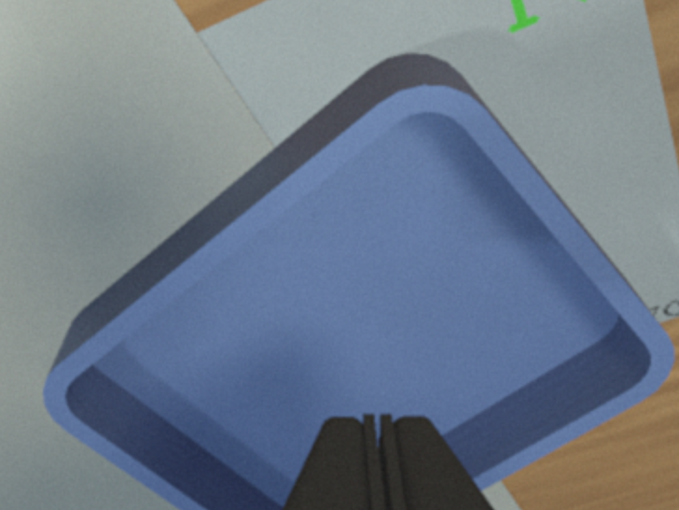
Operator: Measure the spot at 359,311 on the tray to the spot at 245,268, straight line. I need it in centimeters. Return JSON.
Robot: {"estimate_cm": 3.2}
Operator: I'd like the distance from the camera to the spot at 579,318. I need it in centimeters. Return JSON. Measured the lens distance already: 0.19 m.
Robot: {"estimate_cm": 19}
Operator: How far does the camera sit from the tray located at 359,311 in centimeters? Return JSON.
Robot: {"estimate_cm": 18.5}
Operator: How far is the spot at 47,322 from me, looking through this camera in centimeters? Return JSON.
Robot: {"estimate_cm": 18.5}
